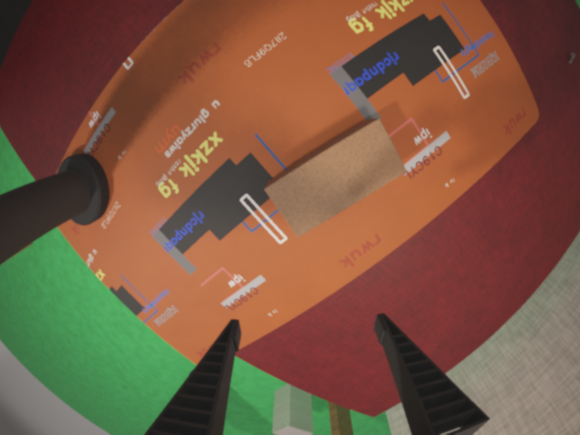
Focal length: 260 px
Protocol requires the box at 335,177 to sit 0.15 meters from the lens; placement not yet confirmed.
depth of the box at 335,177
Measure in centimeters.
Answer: 21.7 centimetres
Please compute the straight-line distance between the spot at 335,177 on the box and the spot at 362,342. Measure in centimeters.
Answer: 24.6 centimetres
